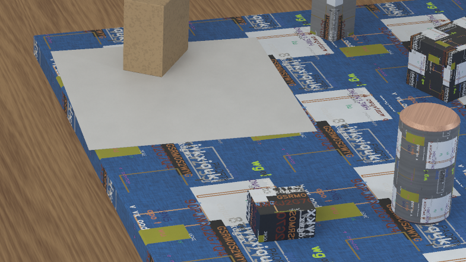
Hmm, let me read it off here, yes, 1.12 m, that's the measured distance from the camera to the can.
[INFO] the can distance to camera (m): 1.12
